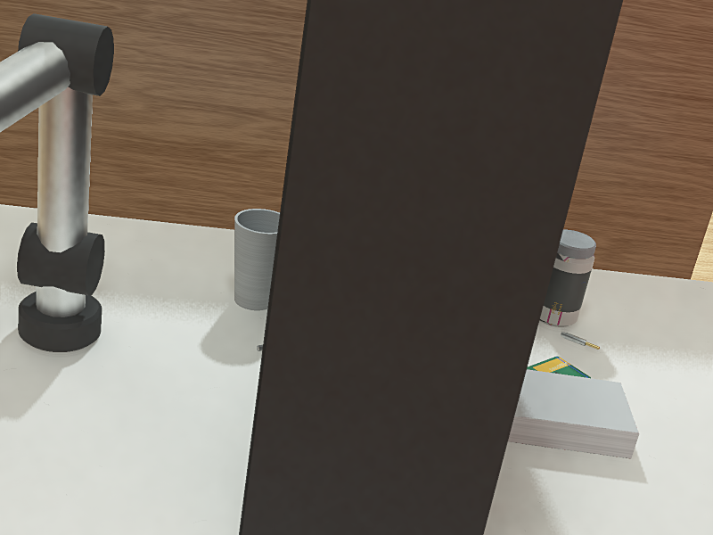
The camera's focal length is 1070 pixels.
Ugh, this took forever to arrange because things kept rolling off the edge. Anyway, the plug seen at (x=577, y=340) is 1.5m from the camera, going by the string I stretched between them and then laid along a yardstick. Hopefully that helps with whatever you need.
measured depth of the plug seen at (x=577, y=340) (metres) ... 1.5
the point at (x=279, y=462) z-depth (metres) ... 0.961
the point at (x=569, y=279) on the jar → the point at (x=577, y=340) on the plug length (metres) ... 0.086
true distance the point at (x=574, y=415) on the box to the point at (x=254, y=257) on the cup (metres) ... 0.457
